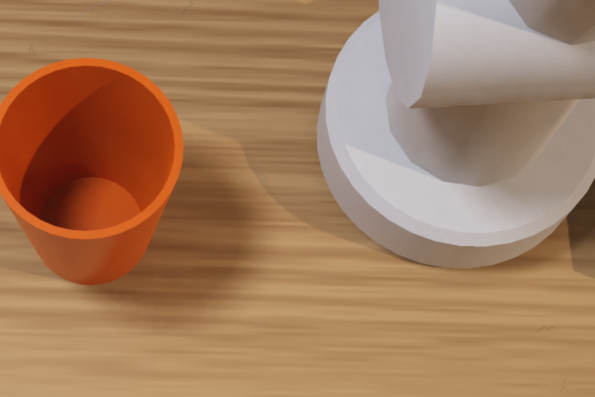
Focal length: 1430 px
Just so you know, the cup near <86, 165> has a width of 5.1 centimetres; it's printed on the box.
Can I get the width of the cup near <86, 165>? 5.1 centimetres.
